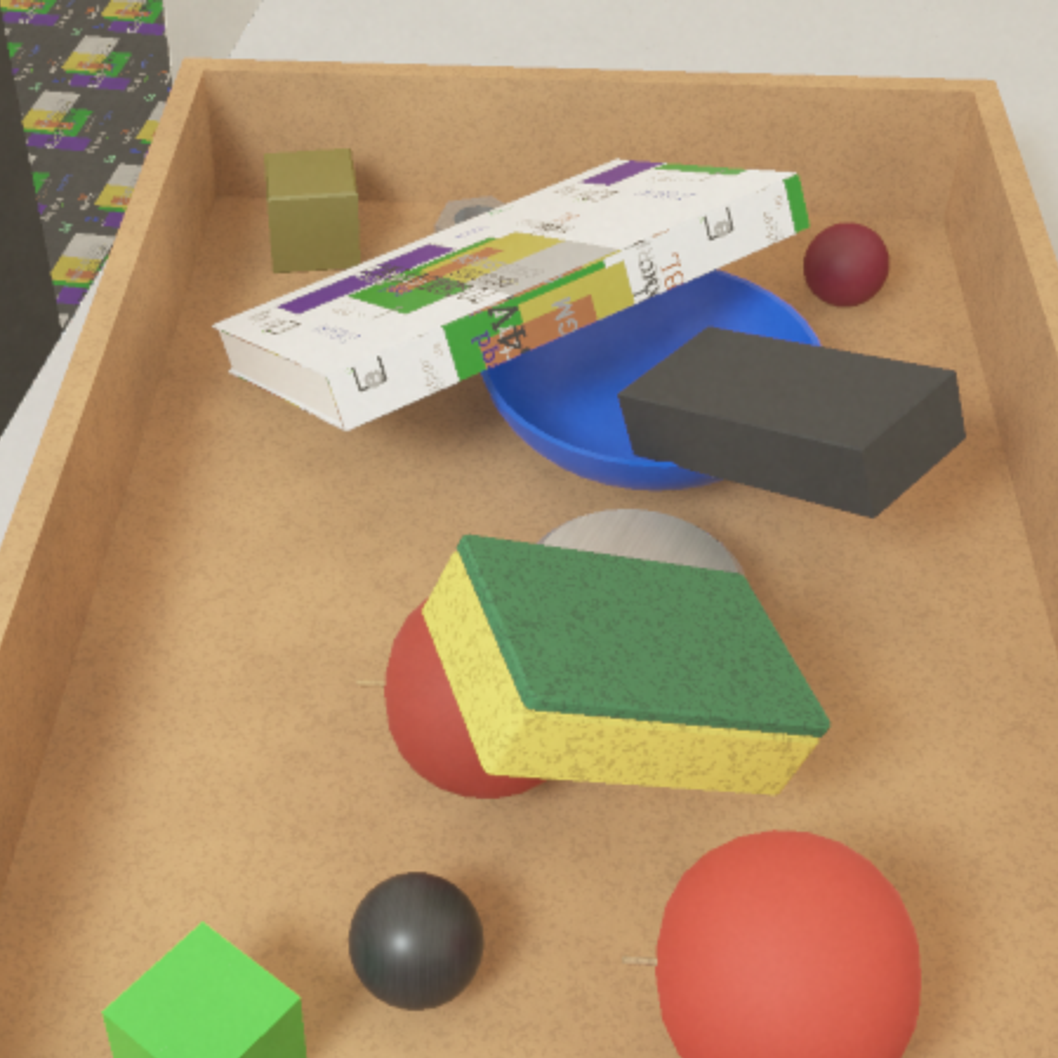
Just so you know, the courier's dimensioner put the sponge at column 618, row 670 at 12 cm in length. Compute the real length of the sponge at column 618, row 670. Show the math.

True size = 12.0 cm (your figure)
So the length is 12.0 cm.
